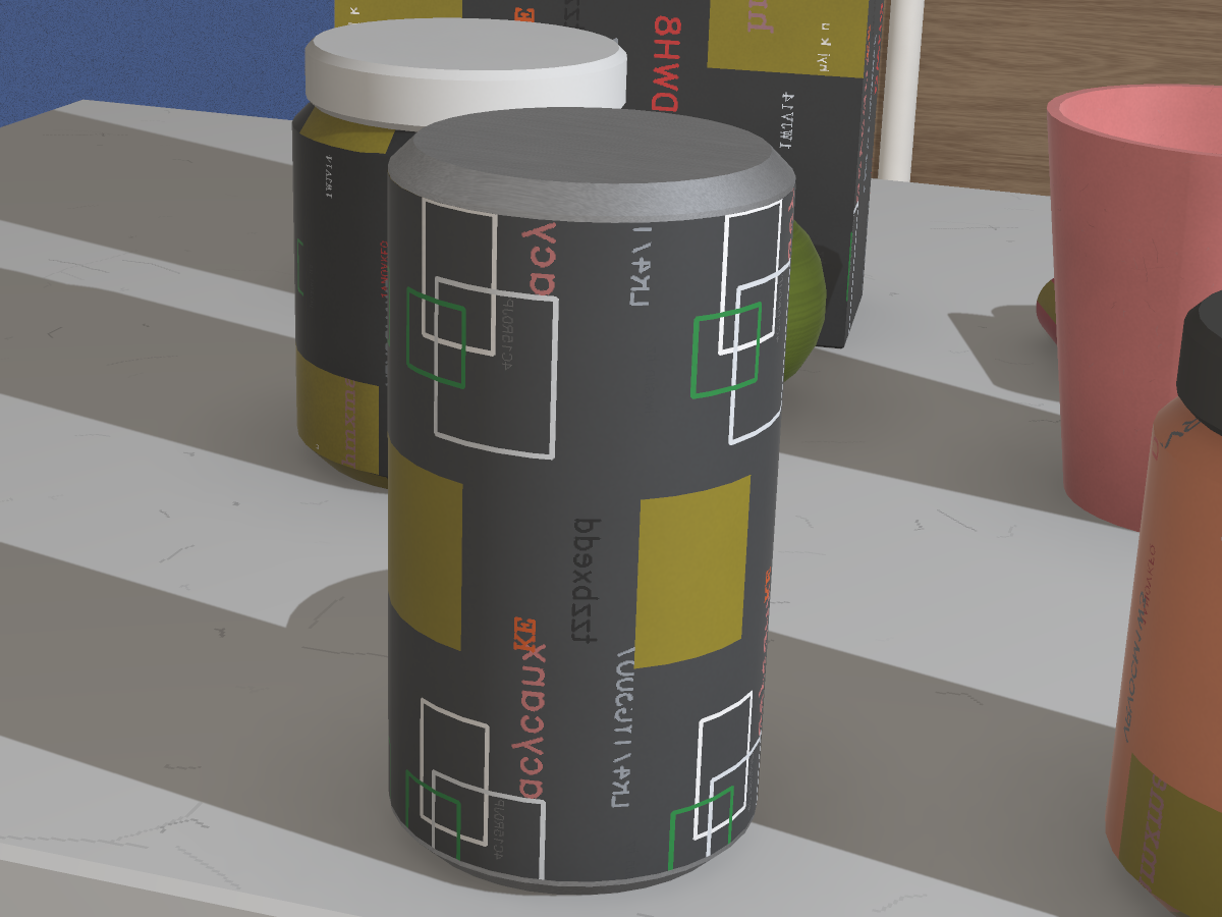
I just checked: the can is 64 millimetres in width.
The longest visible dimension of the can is 133 millimetres.
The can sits 346 millimetres from the camera.
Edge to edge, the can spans 64 millimetres.
